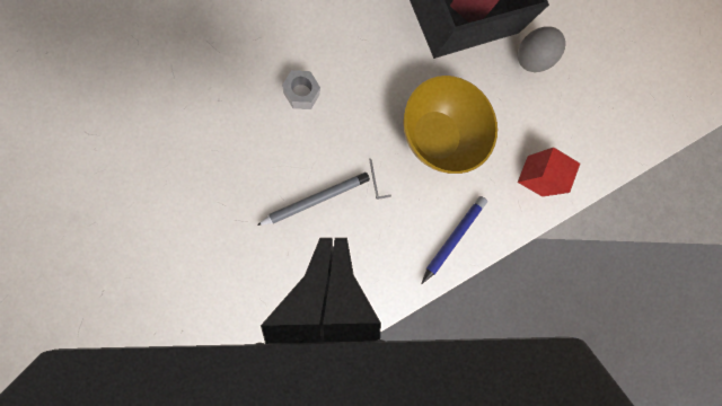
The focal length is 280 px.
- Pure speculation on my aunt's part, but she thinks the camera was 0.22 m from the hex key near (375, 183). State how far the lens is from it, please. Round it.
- 0.36 m.
